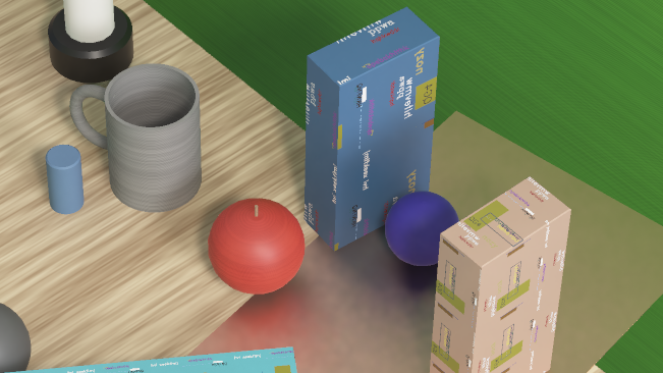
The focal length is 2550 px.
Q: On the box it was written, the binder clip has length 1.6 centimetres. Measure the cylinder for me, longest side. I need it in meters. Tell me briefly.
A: Estimated 0.06 meters.
